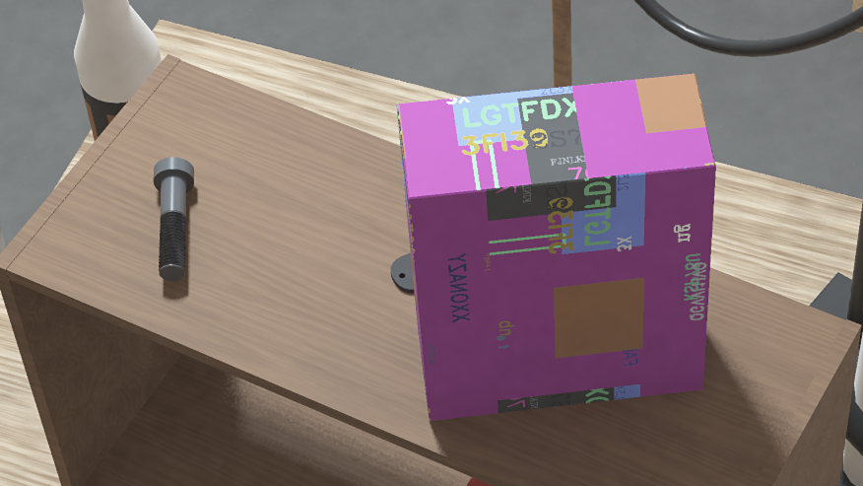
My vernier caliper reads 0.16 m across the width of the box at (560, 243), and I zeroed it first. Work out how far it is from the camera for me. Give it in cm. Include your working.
Actual size = 16.0 cm (your figure)
Opposite edges: (412, 262), (711, 231)
Size in the image = sqrt((711 - 412)^2 + (262 - 231)^2) = 301 px
Focal length: about 2470 px
Depth = focal length * actual size / size in the image = 2470 * 16.0 / 301 = 131.3 cm
